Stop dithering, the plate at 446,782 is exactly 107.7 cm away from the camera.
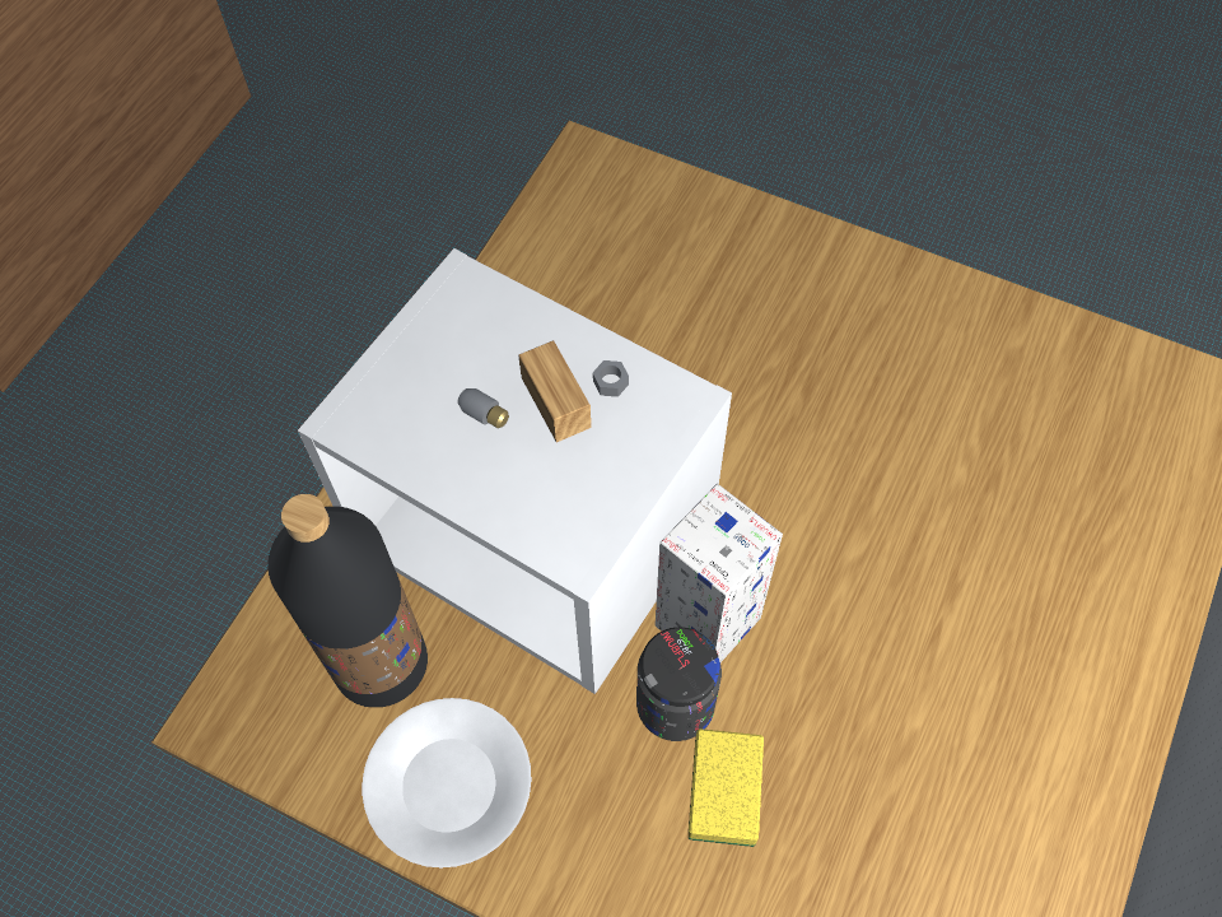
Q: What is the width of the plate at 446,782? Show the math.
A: Distance from the camera = 107.7 cm (your figure)
Edge pixels: (363, 782), (530, 782)
Apparent span = 530 − 363 = 167 px
Focal length ≈ 1250 px
True span = distance from the camera × apparent span / focal length = 107.7 × 167 / 1250 = 14.4 cm
